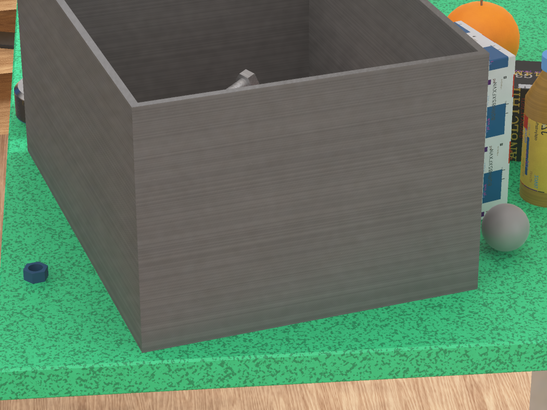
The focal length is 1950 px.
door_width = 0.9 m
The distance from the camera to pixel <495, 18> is 2 m.
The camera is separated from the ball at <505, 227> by 1.7 m.
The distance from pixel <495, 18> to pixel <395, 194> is 0.5 m.
